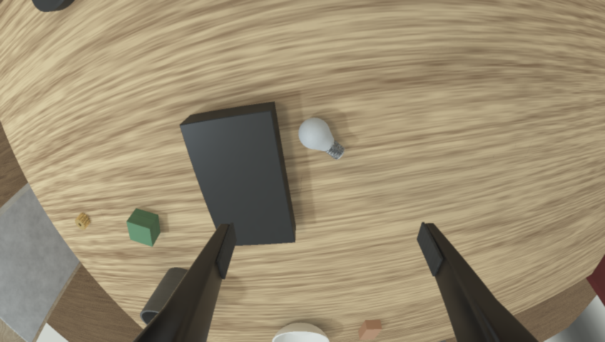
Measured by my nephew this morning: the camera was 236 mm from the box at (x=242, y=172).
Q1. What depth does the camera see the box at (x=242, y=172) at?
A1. 236 mm.

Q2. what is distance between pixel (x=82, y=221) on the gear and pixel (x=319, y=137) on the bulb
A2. 355 mm.

